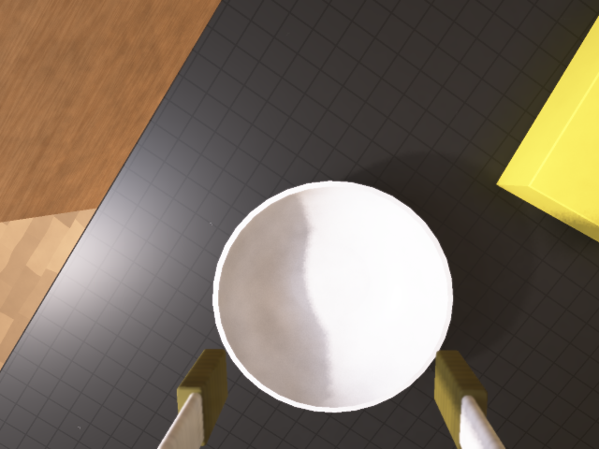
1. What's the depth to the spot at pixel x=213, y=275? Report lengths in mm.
around 267mm
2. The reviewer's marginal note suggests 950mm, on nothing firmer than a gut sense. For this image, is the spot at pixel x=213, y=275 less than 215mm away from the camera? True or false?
false
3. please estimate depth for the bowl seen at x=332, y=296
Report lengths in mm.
around 259mm
